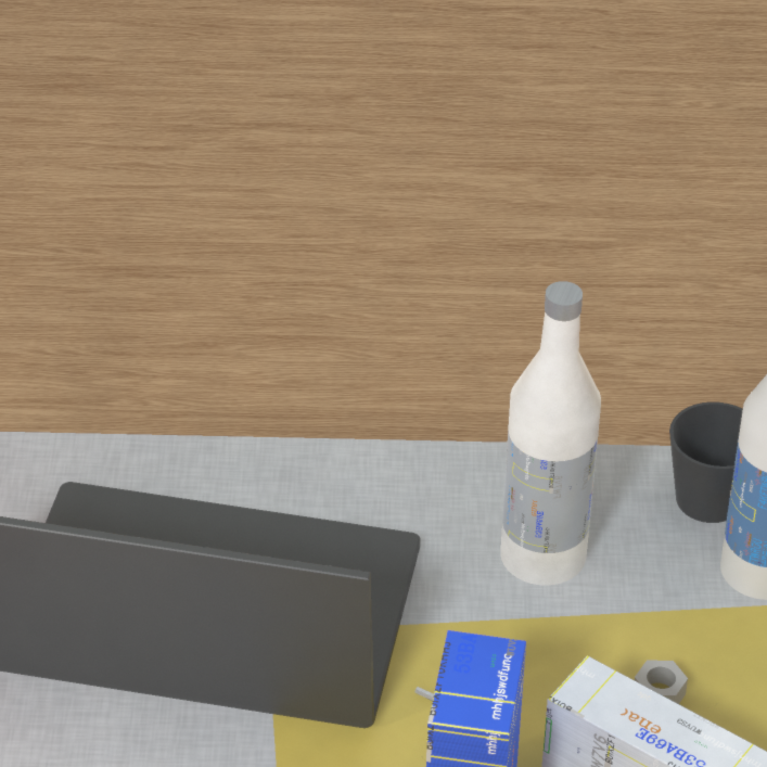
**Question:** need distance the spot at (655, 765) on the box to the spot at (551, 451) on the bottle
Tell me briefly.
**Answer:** Roughly 0.3 metres in a straight line.

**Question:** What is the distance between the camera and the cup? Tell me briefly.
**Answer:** 2.36 metres, roughly.

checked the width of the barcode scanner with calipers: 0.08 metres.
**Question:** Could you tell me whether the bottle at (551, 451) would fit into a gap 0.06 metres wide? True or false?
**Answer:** false

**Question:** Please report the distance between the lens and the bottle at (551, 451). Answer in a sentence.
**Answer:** I'd estimate 2.16 metres.

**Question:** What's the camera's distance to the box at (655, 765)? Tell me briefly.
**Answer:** About 2 metres from the camera.

